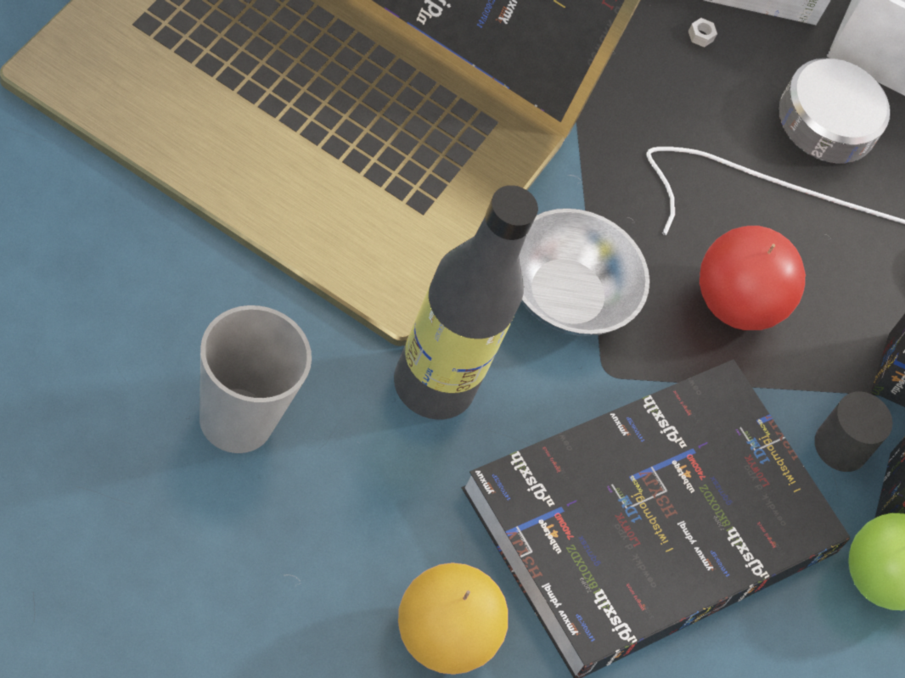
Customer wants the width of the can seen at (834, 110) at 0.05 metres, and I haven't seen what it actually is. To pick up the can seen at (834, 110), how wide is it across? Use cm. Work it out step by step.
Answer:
Distance from the camera ≈ 171.4 cm
Edges: (789, 81), (877, 139)
Size in the image = √((877 − 789)² + (139 − 81)²) = 105 px
Focal length ≈ 2150 px
True size = distance from the camera × size in the image ÷ focal length = 171.4 × 105 ÷ 2150 = 8.4 cm
